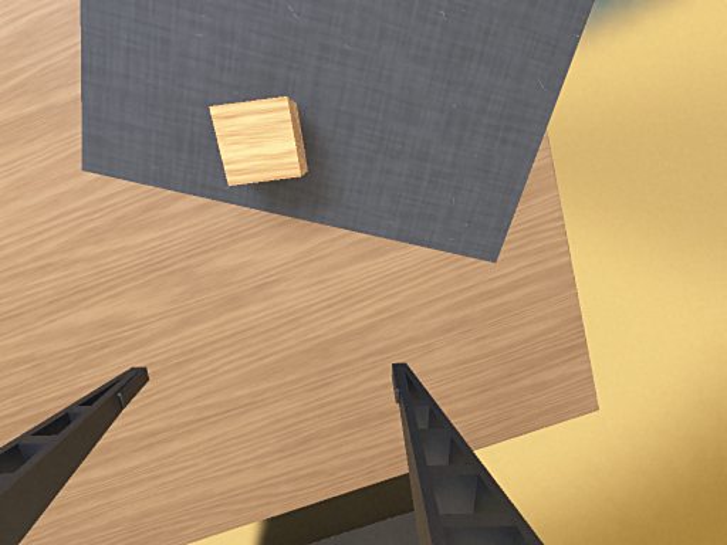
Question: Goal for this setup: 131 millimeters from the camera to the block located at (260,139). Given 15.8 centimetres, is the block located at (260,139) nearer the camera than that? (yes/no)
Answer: no

